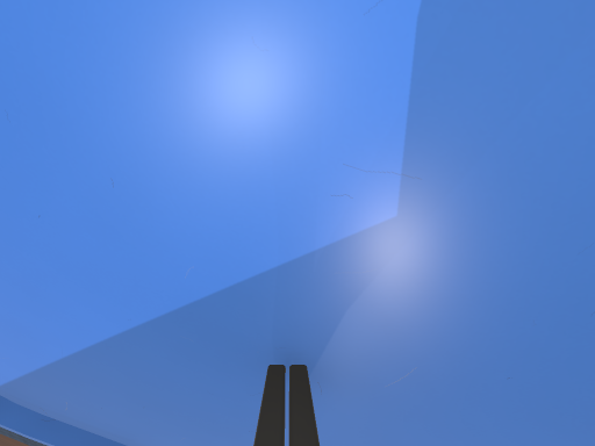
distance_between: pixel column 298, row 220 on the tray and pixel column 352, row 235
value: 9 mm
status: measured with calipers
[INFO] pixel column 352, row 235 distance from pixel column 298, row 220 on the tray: 9 mm
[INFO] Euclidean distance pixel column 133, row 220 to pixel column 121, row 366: 65 mm
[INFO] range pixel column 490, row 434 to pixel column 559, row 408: 19 mm
